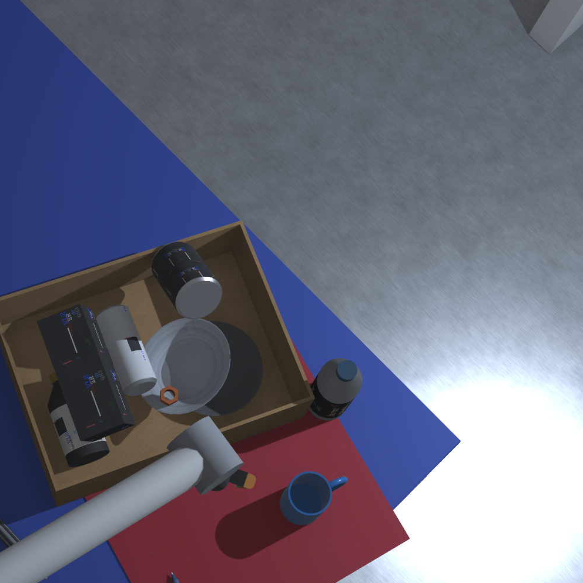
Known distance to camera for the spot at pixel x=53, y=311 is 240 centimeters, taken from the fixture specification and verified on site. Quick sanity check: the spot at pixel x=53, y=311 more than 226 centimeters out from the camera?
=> Yes
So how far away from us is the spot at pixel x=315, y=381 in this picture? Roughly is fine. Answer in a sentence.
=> That's 233 centimeters.
